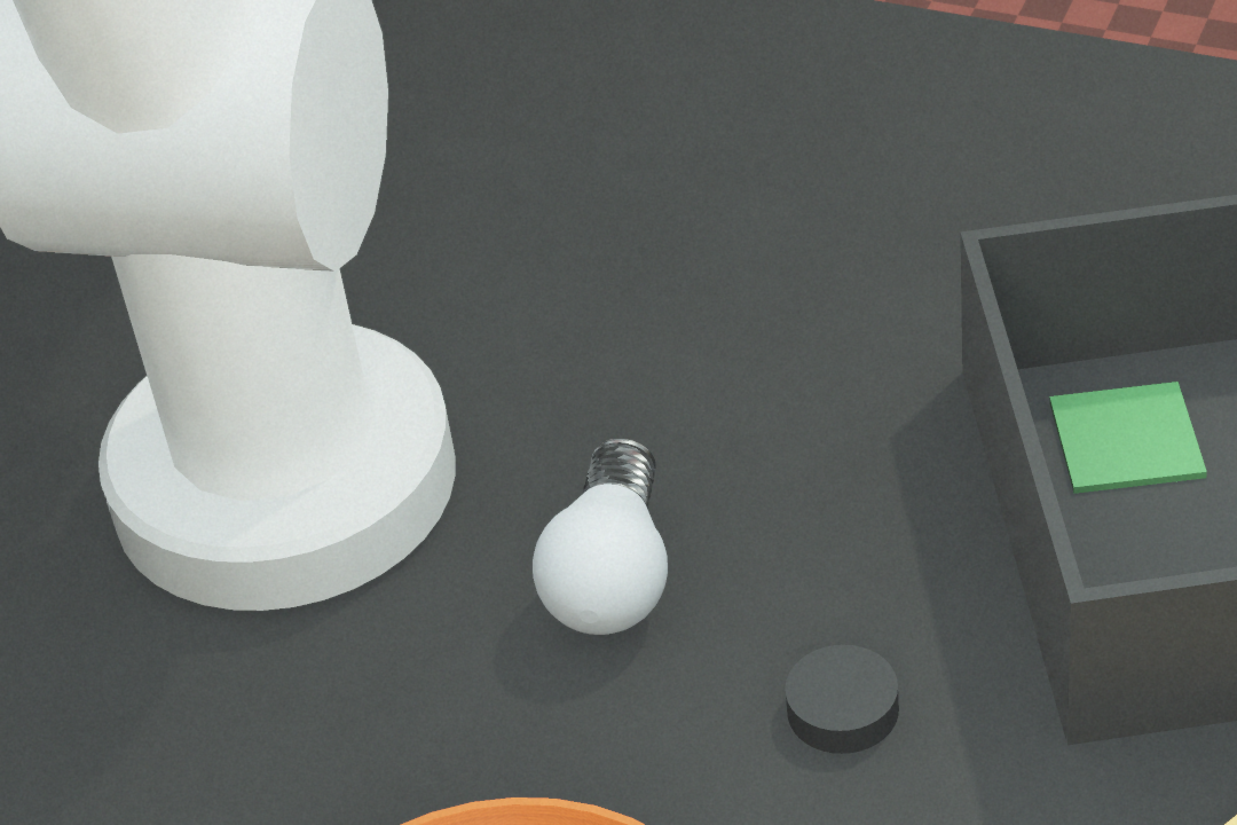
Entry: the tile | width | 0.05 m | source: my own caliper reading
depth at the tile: 1.017 m.
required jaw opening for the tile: 0.05 m.
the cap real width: 0.039 m.
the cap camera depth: 0.925 m.
